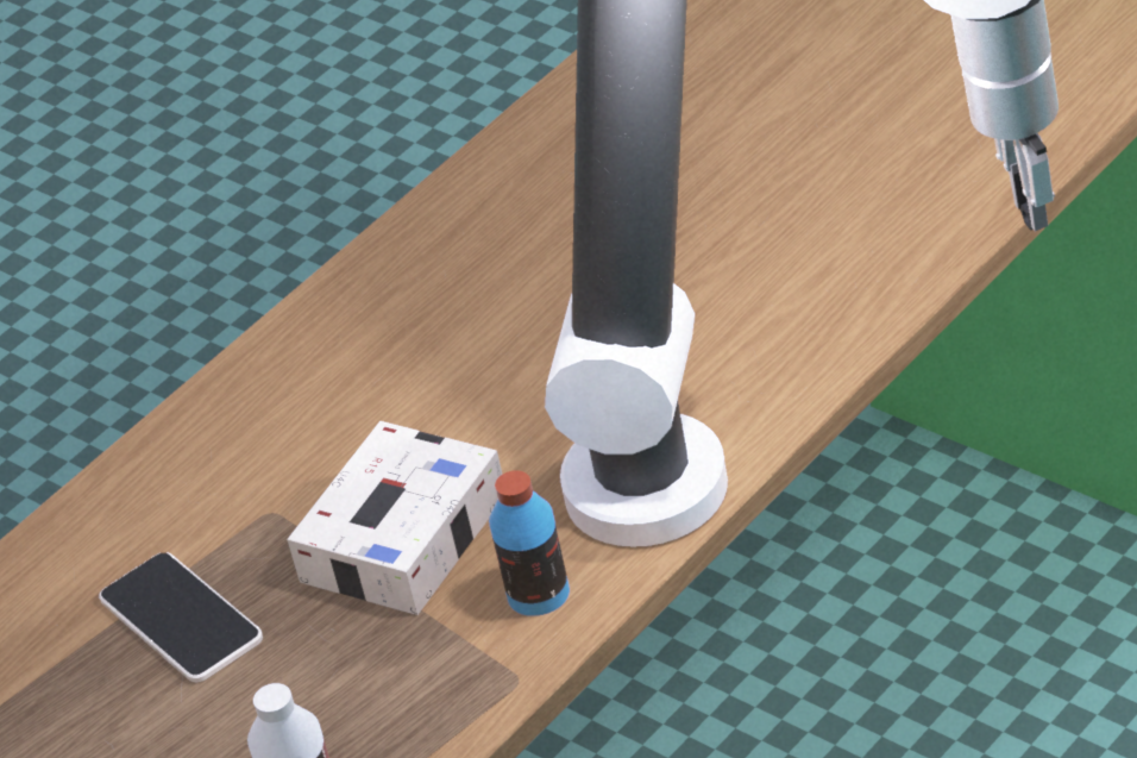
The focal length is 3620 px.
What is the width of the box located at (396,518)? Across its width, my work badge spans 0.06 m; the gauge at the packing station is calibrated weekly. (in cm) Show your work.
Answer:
Depth ≈ 313.5 cm
Edge pixels: (339, 473), (457, 560)
Size in pixels = sqrt((457 - 339)^2 + (560 - 473)^2) = 147 px
True size = depth * size in pixels / focal length = 313.5 * 147 / 3620 = 12.7 cm
